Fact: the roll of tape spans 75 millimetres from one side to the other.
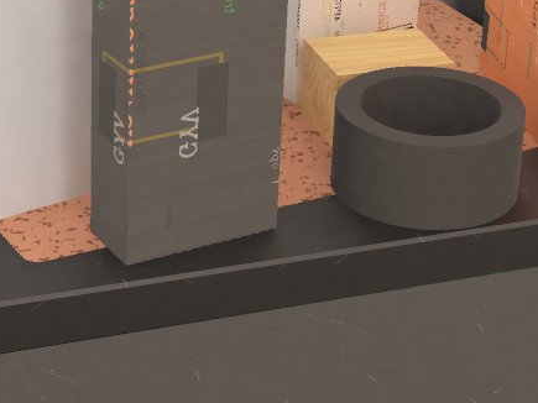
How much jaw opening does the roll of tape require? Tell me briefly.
75 millimetres, as you mentioned.

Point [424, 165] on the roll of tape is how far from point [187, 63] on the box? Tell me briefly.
It comes to 109 millimetres.

